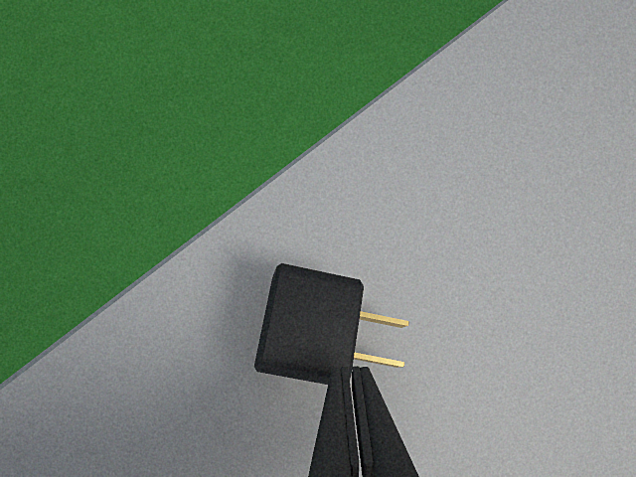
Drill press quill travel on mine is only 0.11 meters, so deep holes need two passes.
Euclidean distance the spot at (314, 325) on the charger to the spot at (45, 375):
0.081 meters
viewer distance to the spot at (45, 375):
0.143 meters
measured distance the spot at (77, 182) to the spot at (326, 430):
0.955 meters
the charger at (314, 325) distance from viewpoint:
0.14 meters
